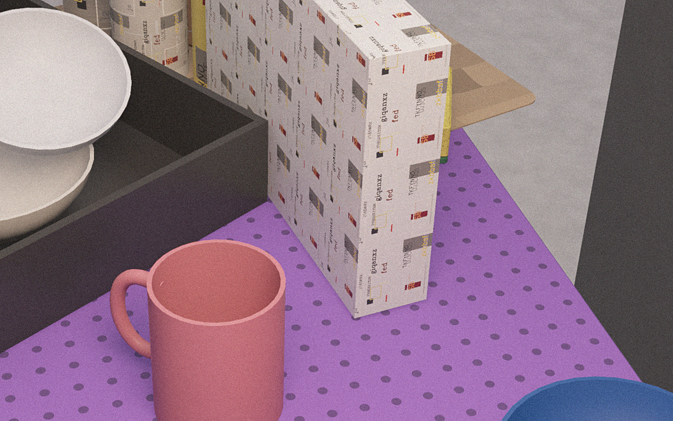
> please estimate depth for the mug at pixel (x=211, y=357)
78.3 cm
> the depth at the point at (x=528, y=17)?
335.7 cm
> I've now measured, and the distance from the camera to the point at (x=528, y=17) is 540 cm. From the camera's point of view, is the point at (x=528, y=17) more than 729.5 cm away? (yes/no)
no
